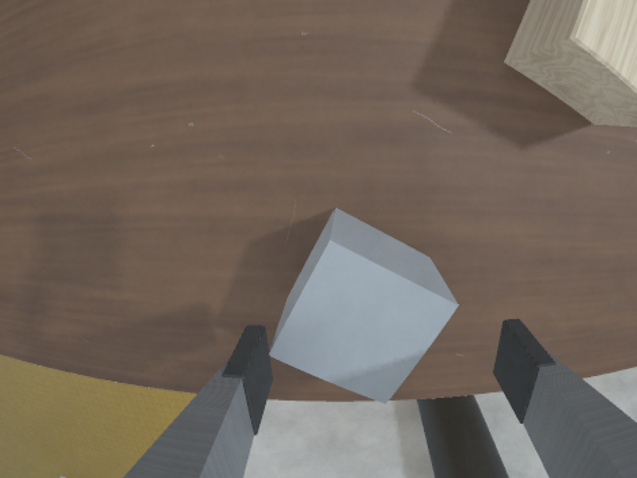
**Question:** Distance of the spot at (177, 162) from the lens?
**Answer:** The depth is 0.136 meters.

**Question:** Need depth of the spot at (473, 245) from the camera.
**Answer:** Estimated at 0.137 meters.

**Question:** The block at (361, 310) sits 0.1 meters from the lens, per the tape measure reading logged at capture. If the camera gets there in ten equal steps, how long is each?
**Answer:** It works out to 0.01 meters.

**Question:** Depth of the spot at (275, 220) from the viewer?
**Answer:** 0.137 meters.

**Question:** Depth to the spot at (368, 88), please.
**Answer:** The depth is 0.121 meters.

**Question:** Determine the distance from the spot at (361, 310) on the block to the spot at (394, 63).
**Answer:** I get 0.084 meters.

